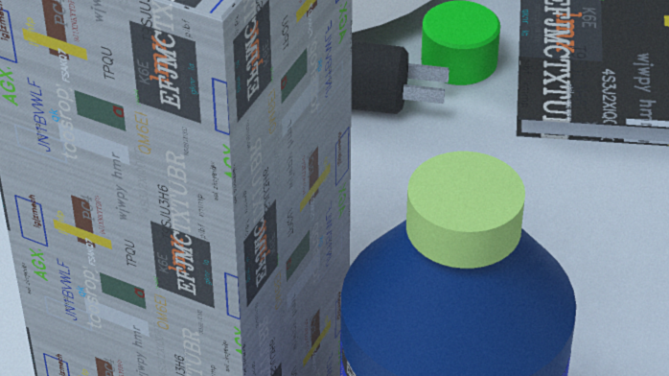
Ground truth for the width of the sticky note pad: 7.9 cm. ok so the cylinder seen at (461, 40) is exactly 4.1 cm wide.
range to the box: 57.7 cm
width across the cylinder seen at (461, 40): 4.1 cm
